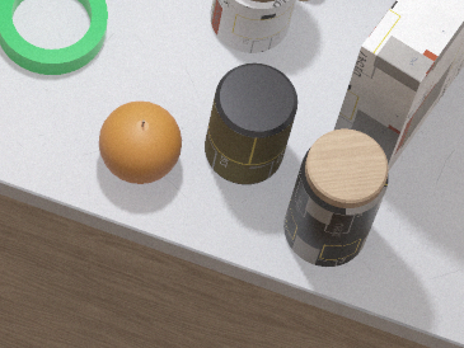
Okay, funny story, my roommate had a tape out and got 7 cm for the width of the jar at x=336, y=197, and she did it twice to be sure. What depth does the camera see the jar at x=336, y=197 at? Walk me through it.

Actual span = 7.0 cm (given)
Edge pixels: (296, 184), (376, 211)
Apparent span = sqrt((376 - 296)^2 + (211 - 184)^2) = 84 px
Focal length ≈ 2230 px
Distance = focal length * actual span / apparent span = 2230 * 7.0 / 84 = 185.8 cm
